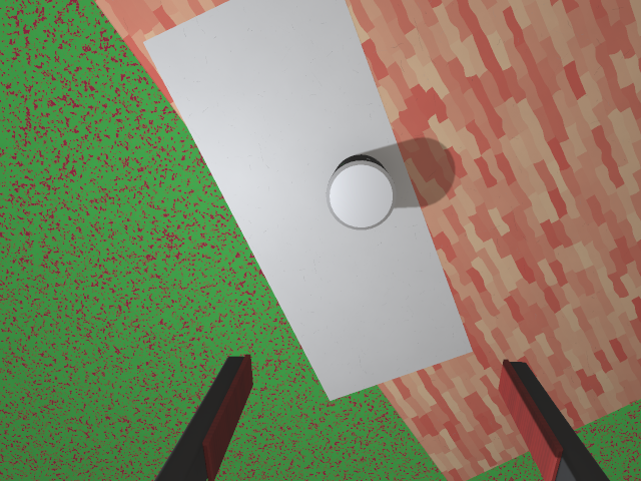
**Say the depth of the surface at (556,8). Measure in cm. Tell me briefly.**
The depth of the surface at (556,8) is 39.6 cm.

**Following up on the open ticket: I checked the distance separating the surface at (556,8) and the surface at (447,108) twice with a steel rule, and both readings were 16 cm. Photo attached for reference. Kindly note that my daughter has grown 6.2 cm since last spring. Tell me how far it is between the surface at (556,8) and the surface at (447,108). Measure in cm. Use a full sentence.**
The 3D distance between the surface at (556,8) and the surface at (447,108) comes to 16 cm.

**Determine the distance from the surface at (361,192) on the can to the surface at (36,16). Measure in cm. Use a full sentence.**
As the crow flies, the surface at (361,192) on the can to the surface at (36,16) is 127.5 cm.

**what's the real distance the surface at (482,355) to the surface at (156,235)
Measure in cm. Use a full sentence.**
The surface at (482,355) and the surface at (156,235) are 111.2 cm apart.

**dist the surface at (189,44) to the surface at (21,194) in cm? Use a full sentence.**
Measured point to point, the surface at (189,44) and the surface at (21,194) are 117.3 cm apart.

